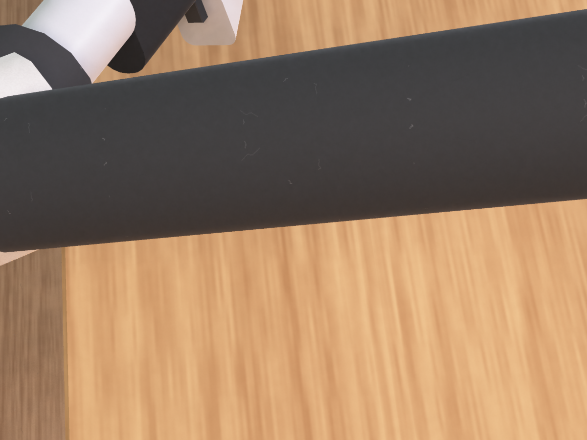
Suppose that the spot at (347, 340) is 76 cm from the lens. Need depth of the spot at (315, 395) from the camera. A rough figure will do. The spot at (315, 395) sits 74 cm from the camera.
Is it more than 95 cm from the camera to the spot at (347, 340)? no
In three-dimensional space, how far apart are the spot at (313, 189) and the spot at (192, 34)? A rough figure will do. The distance from the spot at (313, 189) to the spot at (192, 34) is 24 cm.
